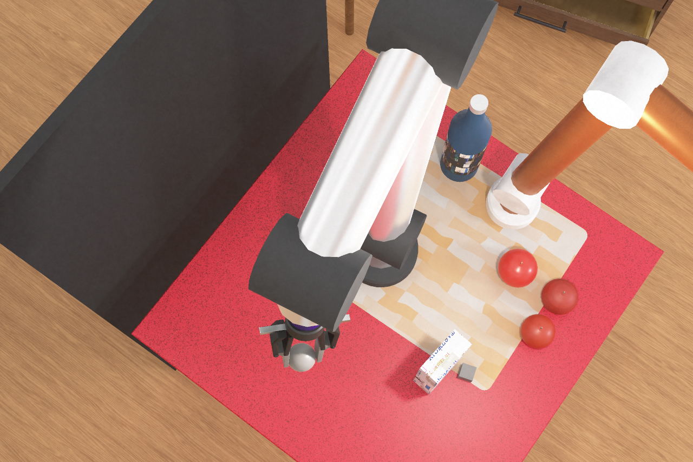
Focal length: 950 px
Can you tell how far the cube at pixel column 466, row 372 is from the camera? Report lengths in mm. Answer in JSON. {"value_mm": 1732}
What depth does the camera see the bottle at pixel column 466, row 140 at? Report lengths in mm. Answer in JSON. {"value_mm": 1668}
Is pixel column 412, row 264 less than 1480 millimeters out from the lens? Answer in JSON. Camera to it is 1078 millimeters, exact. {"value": true}
